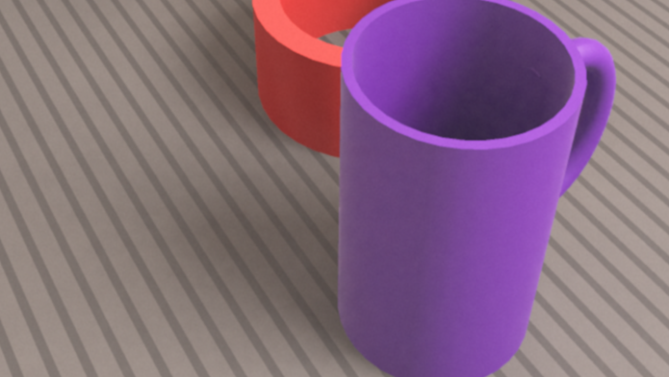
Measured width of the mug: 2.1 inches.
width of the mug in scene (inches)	2.1
